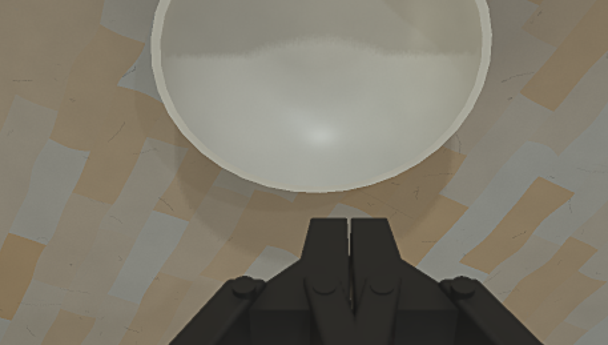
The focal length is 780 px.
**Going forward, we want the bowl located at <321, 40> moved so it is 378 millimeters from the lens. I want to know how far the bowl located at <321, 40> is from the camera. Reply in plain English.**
The camera sees the bowl located at <321, 40> at a depth of 285 millimeters.

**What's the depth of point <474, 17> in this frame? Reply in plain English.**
Point <474, 17> is at a depth of 253 millimeters.

